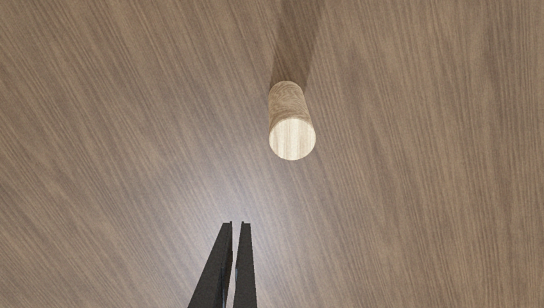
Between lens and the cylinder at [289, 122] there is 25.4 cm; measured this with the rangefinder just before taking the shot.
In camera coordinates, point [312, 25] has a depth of 31.9 cm.
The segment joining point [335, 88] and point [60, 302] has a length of 38.9 cm.
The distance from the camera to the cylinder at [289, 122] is 25.4 cm.
